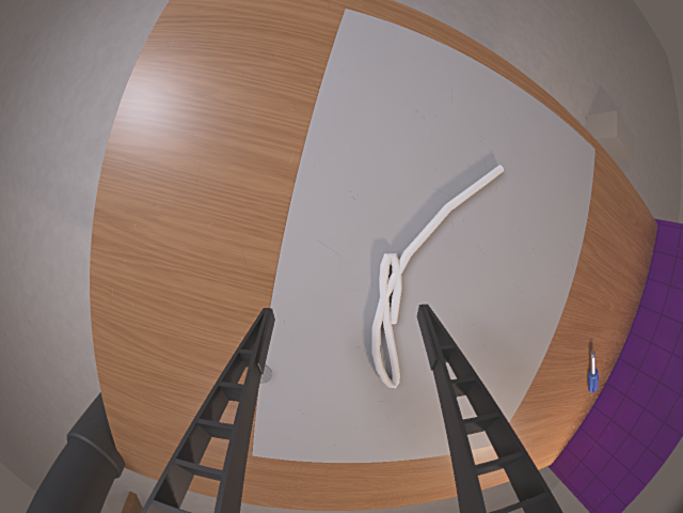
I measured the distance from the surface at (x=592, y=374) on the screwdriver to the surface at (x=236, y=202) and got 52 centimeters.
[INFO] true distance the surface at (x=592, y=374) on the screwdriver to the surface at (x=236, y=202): 52 centimeters.
